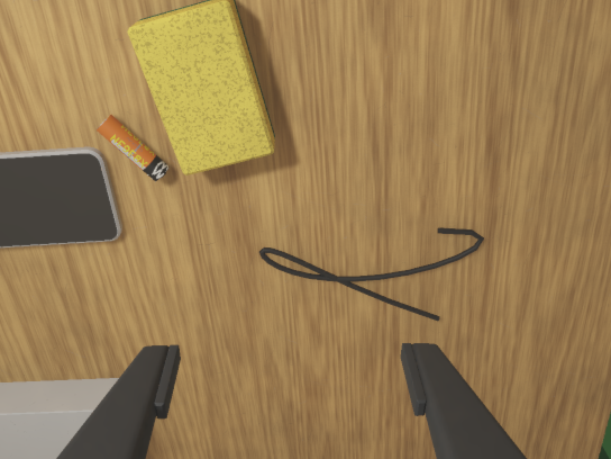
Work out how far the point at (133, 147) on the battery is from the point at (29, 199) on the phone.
about 9 centimetres
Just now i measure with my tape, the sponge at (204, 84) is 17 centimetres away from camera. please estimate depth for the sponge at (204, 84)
17 centimetres
